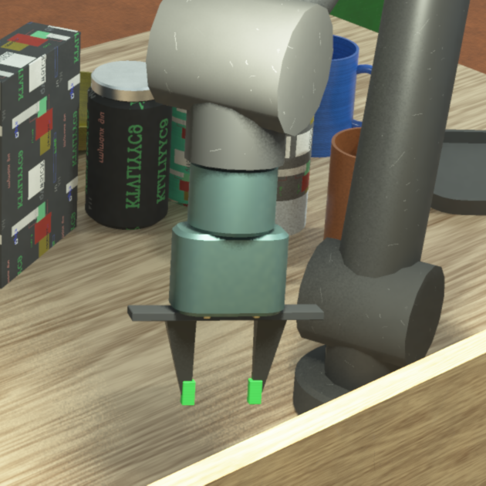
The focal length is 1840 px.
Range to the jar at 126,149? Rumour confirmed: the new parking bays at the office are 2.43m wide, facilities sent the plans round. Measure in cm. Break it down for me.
True size ≈ 8.3 cm
Opposite edges: (86, 144), (170, 146)
Size in the image = √((170 − 86)² + (146 − 144)²) = 84 px
Depth = focal length × true size ÷ size in the image = 1840 × 8.3 ÷ 84 = 181.8 cm
